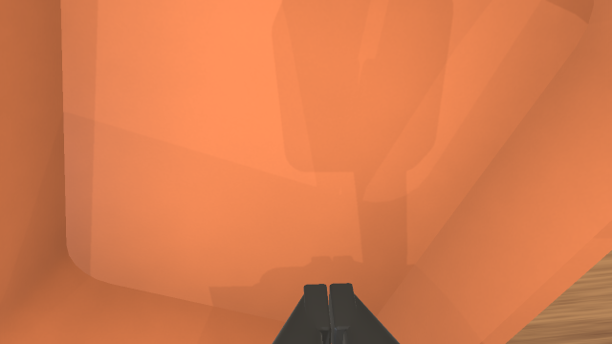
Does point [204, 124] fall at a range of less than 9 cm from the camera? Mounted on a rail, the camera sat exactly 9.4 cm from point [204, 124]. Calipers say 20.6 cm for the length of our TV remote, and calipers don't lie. no
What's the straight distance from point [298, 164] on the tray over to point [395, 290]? 7 cm
